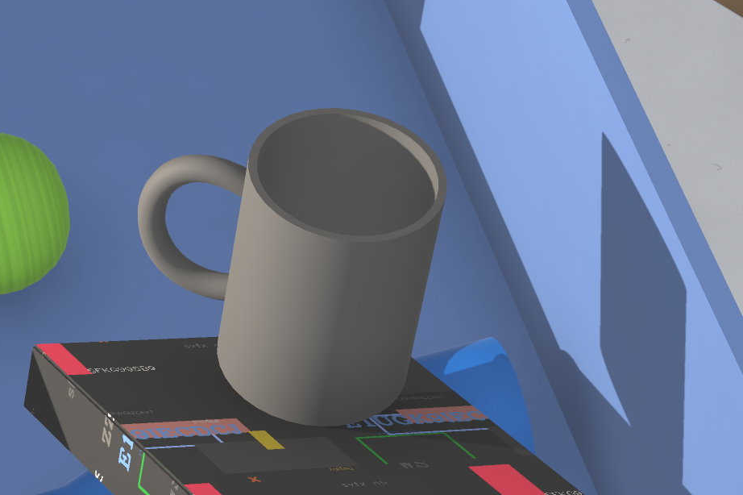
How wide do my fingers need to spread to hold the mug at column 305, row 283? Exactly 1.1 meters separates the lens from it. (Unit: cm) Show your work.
Distance from the camera = 110.0 cm (given)
Opposite edges: (138, 225), (425, 288)
Size in the image = sqrt((425 - 138)**2 + (288 - 225)**2) = 294 px
Focal length ~ 3660 px
True size = distance from the camera * size in the image / focal length = 110.0 * 294 / 3660 = 8.8 cm
